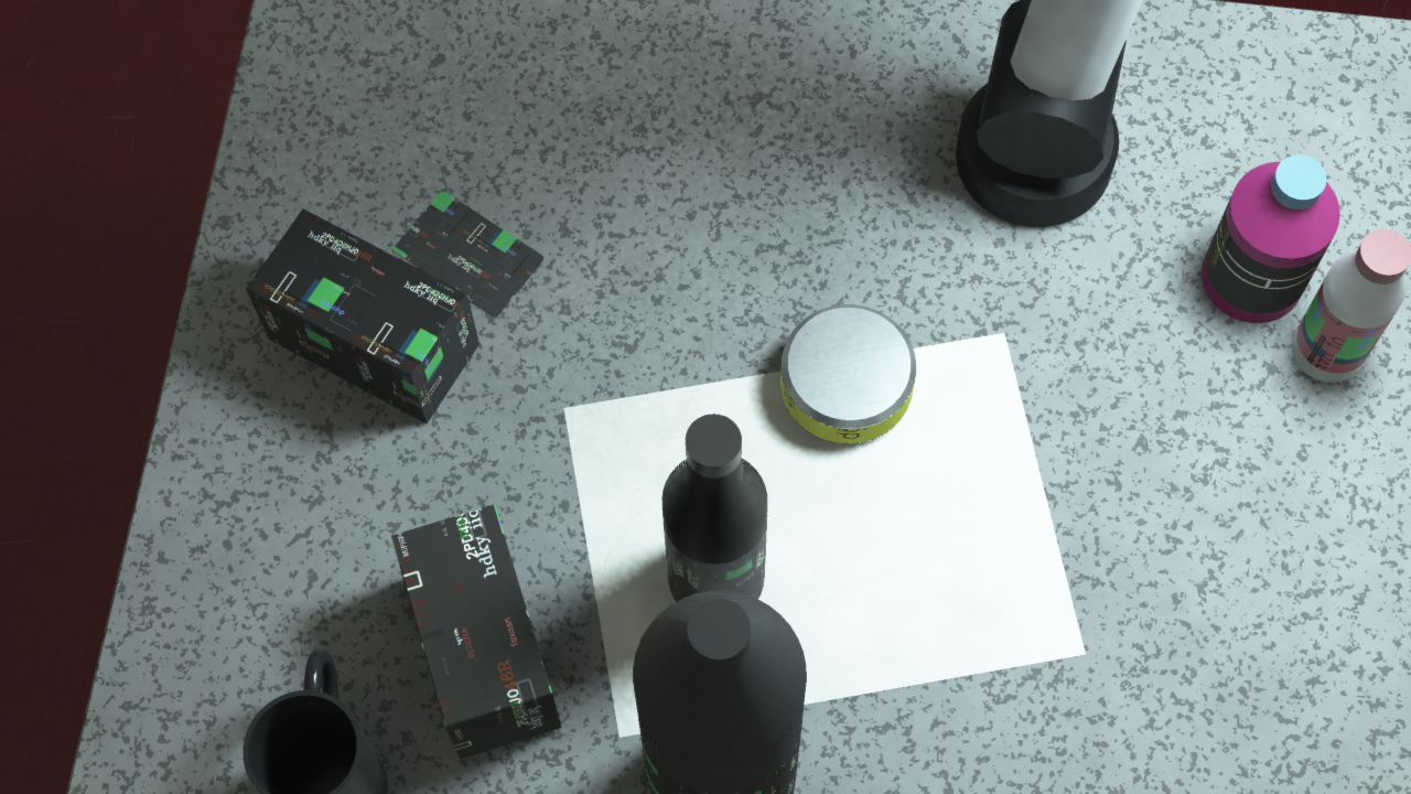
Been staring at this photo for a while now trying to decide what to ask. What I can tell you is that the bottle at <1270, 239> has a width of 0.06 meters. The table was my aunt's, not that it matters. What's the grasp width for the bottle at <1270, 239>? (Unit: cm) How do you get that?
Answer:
Real span = 6.0 cm (from the question)
No estimate is needed, so the answer is 6.0 cm.
